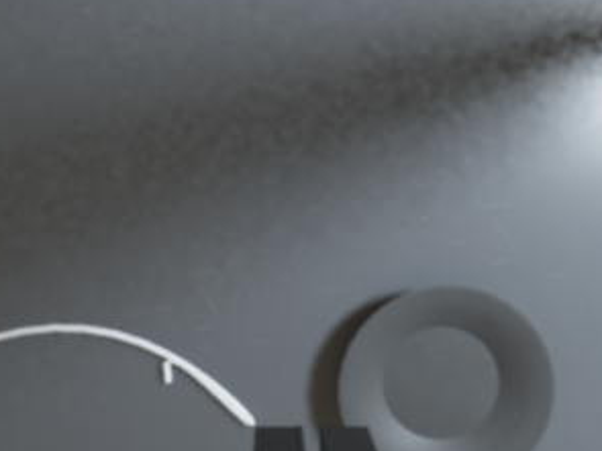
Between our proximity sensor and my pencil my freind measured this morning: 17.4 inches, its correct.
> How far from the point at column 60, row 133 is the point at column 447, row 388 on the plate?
12.8 inches
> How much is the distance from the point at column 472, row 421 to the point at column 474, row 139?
7.8 inches
